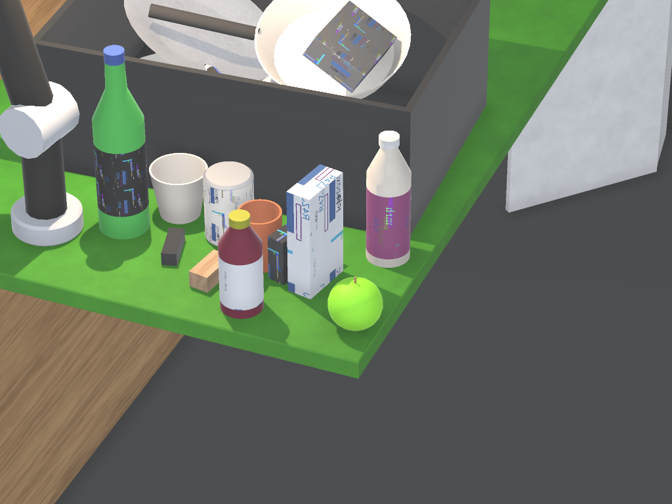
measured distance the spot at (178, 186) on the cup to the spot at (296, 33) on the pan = 0.36 meters.
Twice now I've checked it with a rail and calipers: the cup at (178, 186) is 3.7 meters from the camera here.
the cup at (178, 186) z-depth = 3.7 meters.
